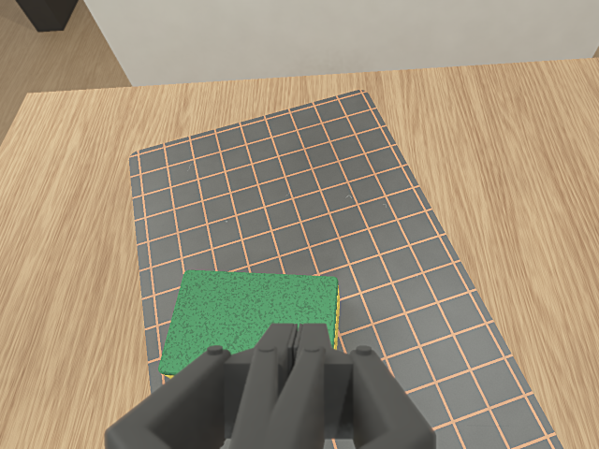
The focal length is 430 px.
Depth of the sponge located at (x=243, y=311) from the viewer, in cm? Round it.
Its depth is about 29 centimeters.
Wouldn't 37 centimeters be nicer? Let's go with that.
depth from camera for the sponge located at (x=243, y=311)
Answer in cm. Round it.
Looks like 29 centimeters.
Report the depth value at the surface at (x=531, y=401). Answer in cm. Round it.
Looks like 27 centimeters.
